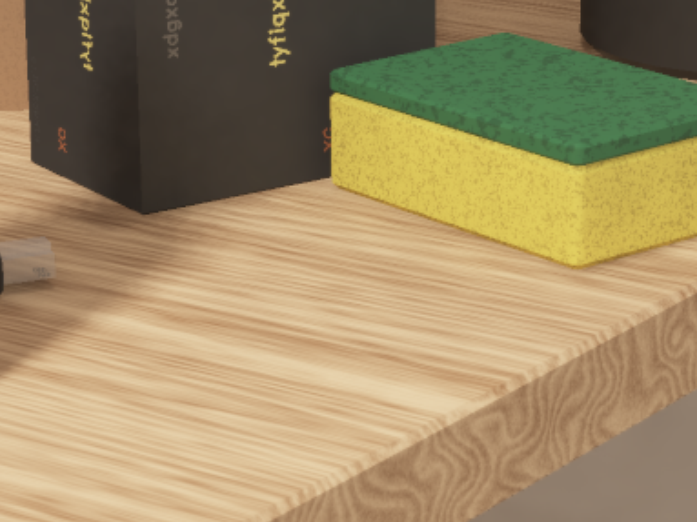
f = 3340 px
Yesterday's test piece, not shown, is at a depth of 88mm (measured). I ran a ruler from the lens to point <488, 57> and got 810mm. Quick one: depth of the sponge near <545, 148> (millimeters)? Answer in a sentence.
The sponge near <545, 148> has a depth from the camera of 743mm.
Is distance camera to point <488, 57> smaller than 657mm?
No
